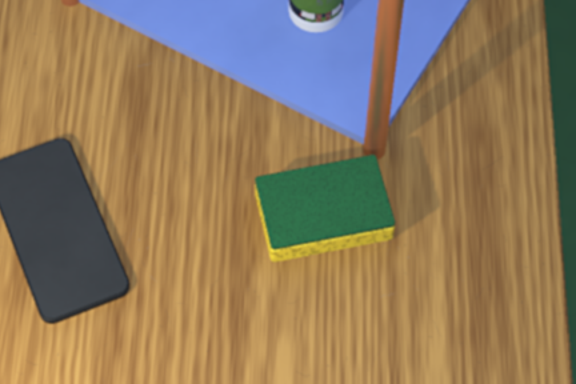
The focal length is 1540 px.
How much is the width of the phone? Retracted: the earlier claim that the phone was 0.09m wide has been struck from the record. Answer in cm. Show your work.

Distance from the camera ≈ 128.6 cm
Edges: (14, 246), (100, 213)
Apparent span = √((100 - 14)² + (246 - 213)²) = 92 px
True span = distance from the camera × apparent span / focal length = 128.6 × 92 / 1540 = 7.7 cm
